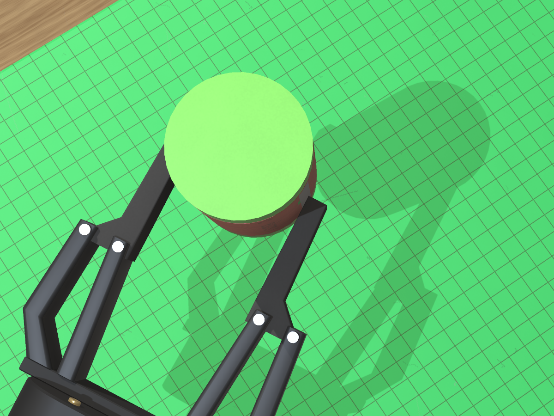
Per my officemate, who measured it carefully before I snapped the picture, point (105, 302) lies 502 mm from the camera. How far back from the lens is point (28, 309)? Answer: 503 mm from the camera.
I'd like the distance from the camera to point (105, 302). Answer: It's 502 mm, as stated.
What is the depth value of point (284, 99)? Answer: 448 mm from the camera.
